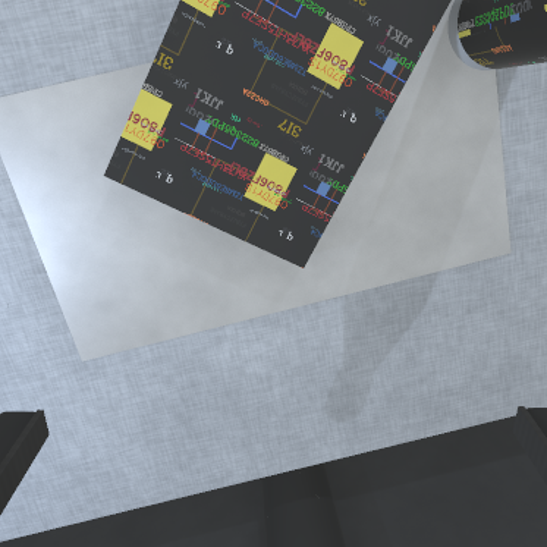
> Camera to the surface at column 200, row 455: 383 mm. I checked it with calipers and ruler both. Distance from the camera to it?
383 mm
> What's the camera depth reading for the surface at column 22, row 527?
392 mm
